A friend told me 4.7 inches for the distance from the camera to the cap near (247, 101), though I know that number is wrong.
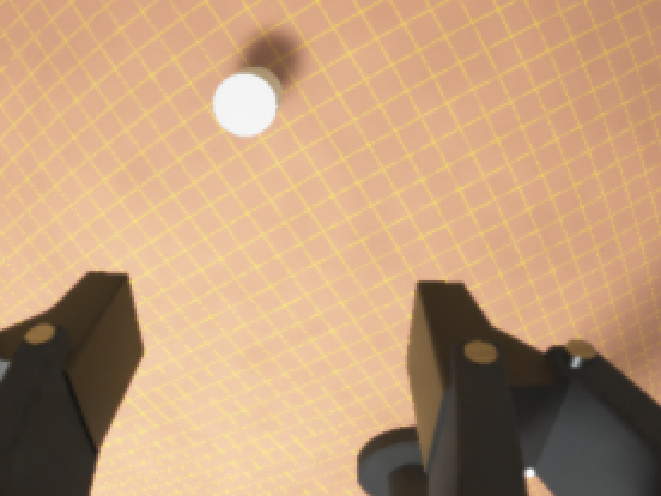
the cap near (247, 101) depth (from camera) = 9.8 inches
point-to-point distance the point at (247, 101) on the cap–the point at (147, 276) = 5.9 inches
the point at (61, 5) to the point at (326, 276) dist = 9.3 inches
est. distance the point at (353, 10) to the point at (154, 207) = 6.6 inches
